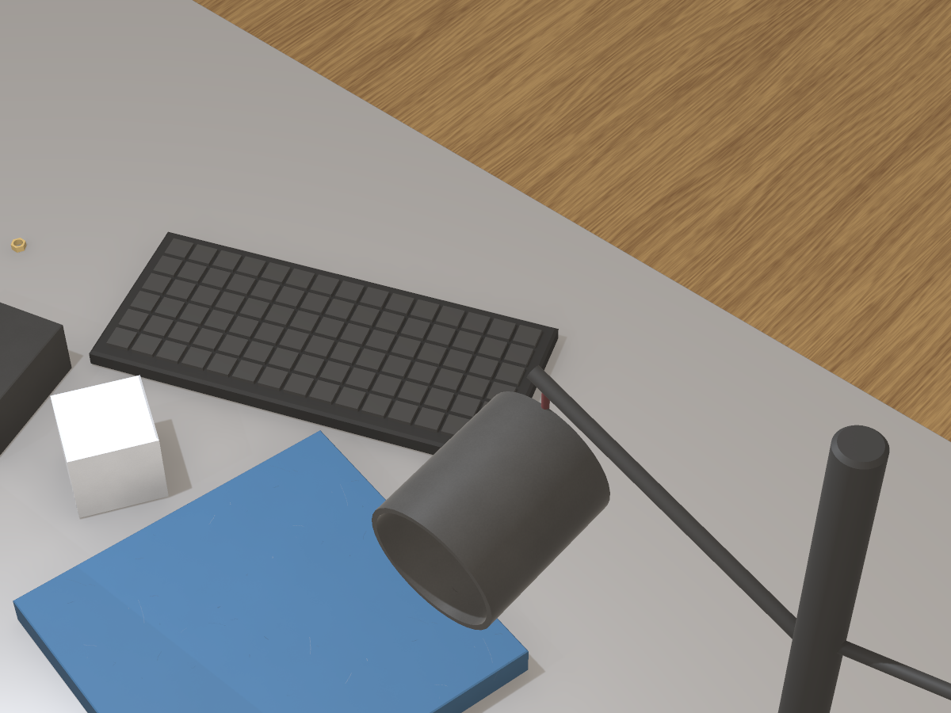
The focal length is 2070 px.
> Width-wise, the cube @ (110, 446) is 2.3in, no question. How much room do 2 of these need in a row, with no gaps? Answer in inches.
4.6
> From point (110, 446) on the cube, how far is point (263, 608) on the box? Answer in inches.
5.7
